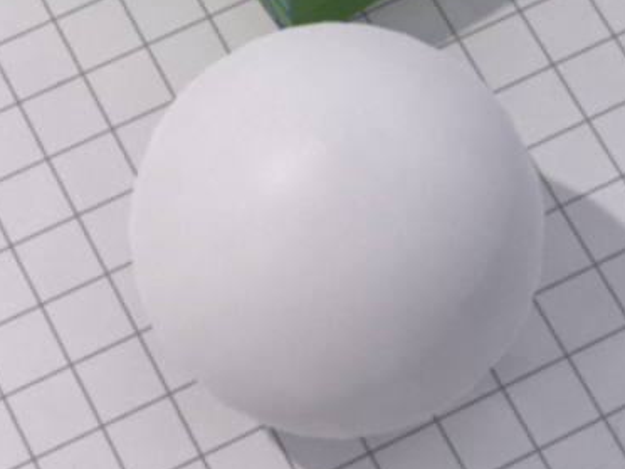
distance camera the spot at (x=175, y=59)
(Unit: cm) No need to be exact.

Around 47 centimetres.

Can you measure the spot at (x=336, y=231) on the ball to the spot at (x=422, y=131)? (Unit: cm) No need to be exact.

Approximately 2 centimetres.

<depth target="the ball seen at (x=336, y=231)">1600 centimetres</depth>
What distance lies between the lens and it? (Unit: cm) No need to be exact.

It looks closer to 39 centimetres, so I'd double-check that 1600 centimetres.

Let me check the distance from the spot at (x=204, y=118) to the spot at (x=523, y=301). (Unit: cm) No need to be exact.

Around 6 centimetres, point to point.

